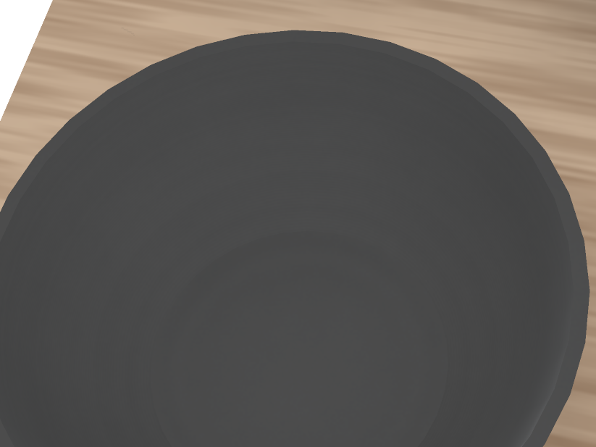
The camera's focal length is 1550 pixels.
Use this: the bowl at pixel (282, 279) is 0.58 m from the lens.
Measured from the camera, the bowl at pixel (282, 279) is 0.58 m away.
